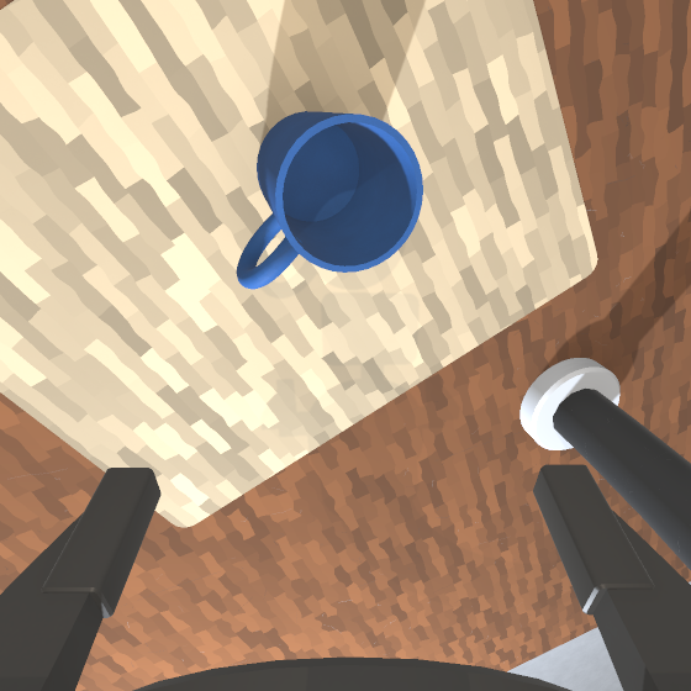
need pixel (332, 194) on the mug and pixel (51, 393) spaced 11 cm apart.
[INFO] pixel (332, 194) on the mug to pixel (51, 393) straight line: 23 cm
